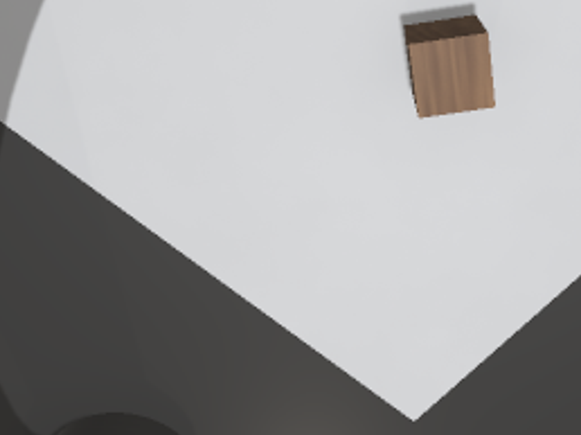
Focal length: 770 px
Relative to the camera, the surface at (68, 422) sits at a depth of 18 in.
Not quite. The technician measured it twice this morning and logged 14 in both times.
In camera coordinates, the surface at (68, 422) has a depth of 14 in.
